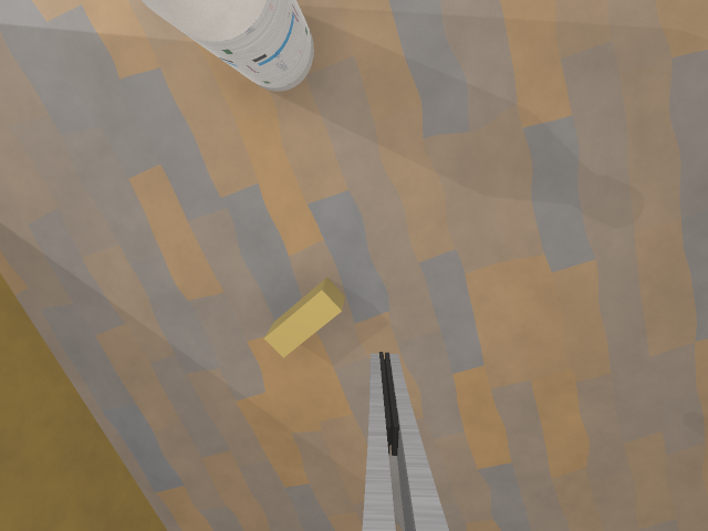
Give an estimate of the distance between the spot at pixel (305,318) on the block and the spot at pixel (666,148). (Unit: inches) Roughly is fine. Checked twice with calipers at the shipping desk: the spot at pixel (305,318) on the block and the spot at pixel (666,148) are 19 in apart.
19 in
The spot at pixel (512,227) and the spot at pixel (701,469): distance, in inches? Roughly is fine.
20 in
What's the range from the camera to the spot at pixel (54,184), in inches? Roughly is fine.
18 in
